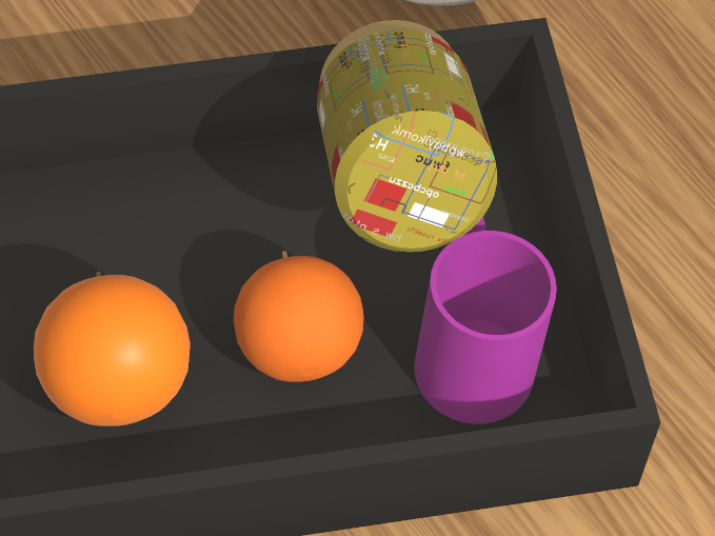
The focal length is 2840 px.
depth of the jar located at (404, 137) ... 1.46 meters
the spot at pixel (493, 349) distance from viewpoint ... 1.48 meters
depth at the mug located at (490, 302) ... 1.57 meters
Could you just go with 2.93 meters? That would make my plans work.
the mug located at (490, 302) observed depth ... 1.57 meters
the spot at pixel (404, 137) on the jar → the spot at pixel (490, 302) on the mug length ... 0.14 meters
